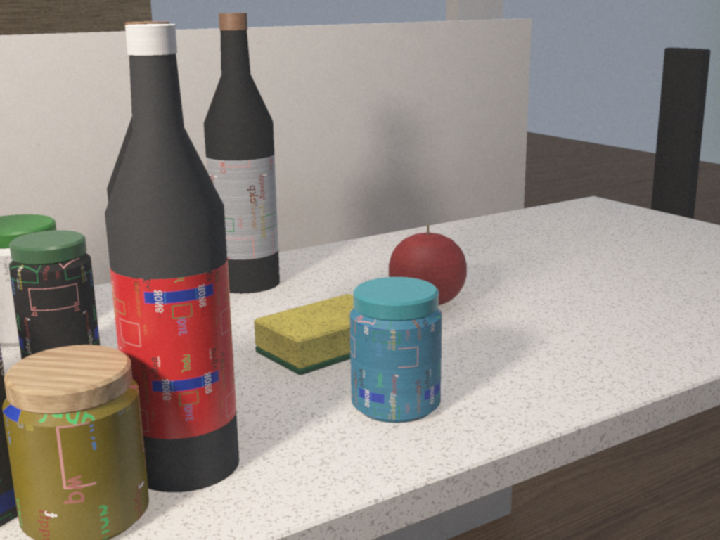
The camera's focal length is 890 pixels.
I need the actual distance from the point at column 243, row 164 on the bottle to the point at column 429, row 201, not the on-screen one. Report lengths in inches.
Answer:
Roughly 23.2 inches.
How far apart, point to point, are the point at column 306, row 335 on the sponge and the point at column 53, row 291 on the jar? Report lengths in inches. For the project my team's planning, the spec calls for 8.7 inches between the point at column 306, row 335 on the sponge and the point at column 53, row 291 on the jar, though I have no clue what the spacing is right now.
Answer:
Close to 8.5 inches.
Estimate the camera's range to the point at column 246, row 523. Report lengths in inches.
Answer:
The depth is 22 inches.
